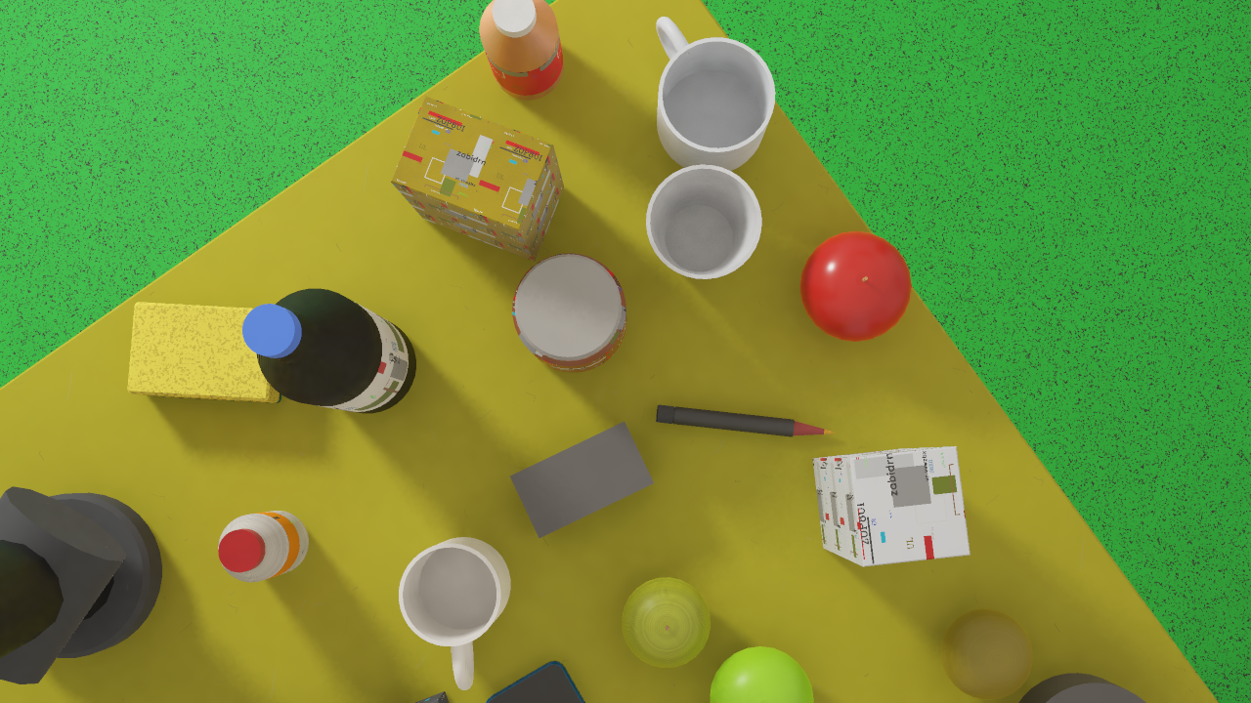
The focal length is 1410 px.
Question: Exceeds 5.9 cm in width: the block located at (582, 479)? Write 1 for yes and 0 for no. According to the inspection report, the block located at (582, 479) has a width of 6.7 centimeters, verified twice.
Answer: 1

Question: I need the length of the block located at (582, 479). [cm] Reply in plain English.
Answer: It's 12.4 cm long.

